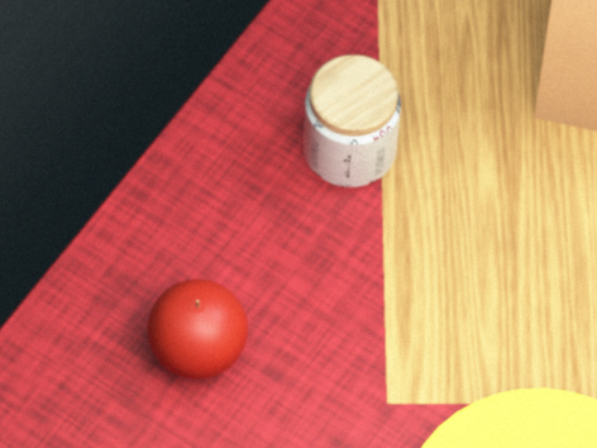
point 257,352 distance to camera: 11.1 feet.
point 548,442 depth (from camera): 10.9 feet.
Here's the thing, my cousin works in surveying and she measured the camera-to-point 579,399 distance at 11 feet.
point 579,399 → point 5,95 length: 2.1 feet.
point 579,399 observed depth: 11 feet.
